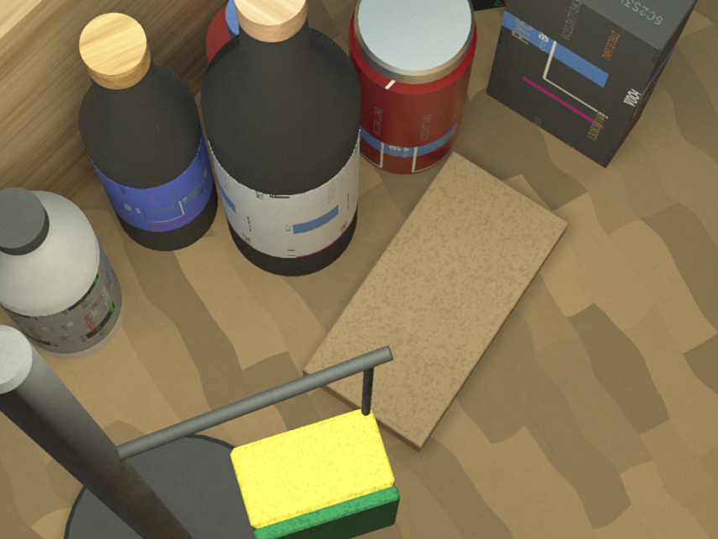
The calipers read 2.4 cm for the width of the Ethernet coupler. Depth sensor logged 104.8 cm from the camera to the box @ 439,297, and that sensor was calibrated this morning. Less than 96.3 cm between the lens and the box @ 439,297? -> No
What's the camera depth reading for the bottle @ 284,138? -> Approx. 84.9 cm
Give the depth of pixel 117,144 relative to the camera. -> Approx. 90.6 cm
